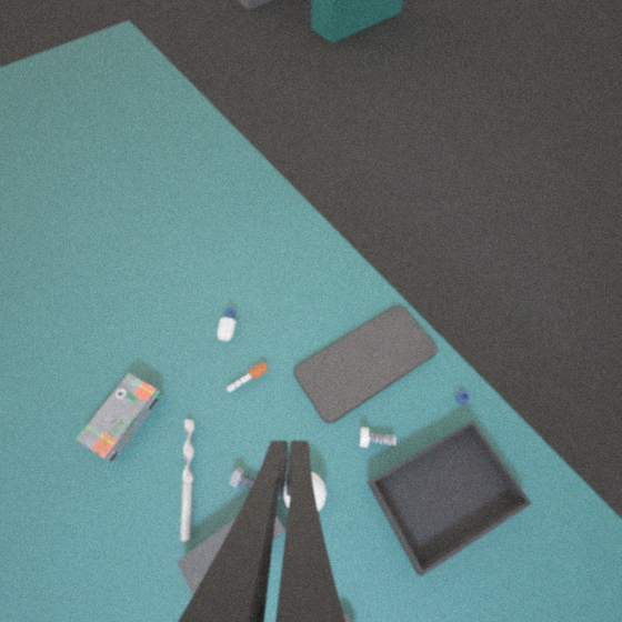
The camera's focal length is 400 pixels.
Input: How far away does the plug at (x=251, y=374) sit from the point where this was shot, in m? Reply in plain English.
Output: Roughly 0.448 m from the viewpoint.
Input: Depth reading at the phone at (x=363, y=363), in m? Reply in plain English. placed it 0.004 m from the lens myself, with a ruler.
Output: 0.004 m can't be right. It looks like about 0.455 m.
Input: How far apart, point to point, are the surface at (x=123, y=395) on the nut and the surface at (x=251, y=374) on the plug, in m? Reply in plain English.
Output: ~0.135 m
